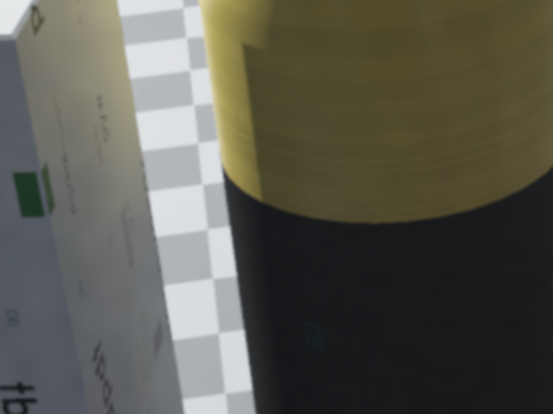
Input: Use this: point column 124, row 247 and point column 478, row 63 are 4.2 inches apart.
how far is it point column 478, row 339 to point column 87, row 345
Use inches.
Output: 3.9 inches
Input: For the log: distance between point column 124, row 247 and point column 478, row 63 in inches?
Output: 4.2 inches
